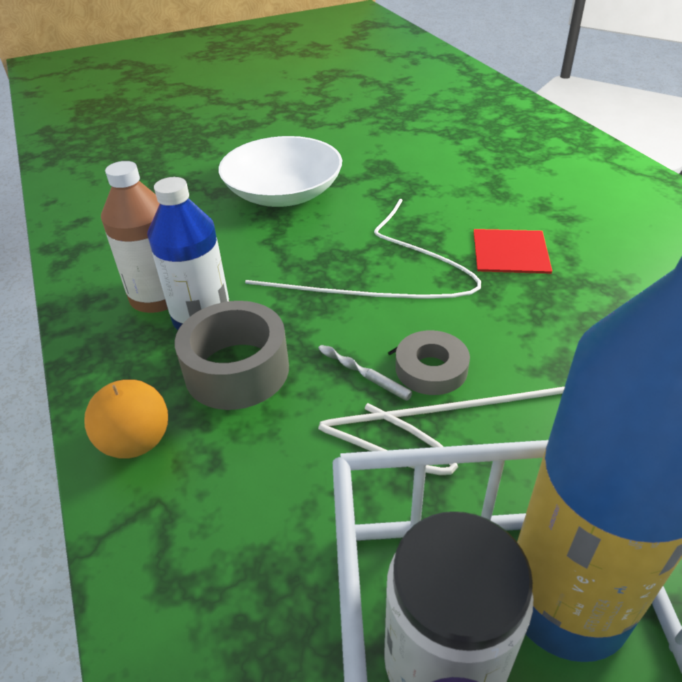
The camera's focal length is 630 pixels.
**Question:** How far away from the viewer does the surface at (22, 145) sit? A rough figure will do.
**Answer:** 104 centimetres

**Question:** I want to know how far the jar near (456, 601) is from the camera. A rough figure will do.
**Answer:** 33 centimetres

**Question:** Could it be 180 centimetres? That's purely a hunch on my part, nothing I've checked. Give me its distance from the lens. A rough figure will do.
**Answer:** 33 centimetres

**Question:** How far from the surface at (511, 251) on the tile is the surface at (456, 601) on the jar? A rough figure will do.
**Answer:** 52 centimetres

